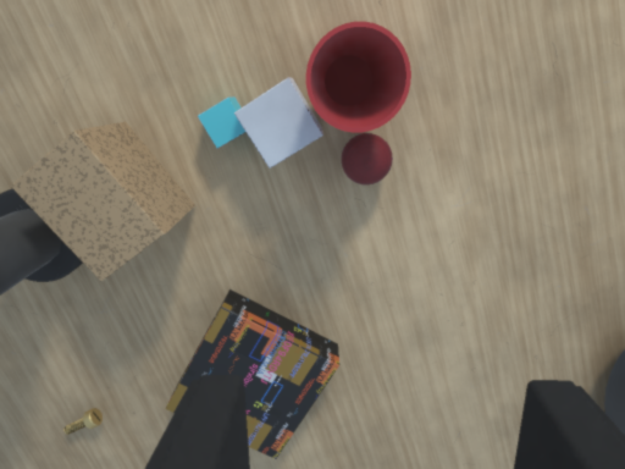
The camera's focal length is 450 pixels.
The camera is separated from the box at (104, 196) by 12.7 inches.
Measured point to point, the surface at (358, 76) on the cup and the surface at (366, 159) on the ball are 2.9 inches apart.
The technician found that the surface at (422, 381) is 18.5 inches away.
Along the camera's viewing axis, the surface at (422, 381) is 18.5 inches out.
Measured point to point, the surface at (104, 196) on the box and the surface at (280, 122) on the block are 5.4 inches apart.
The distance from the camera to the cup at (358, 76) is 14.8 inches.
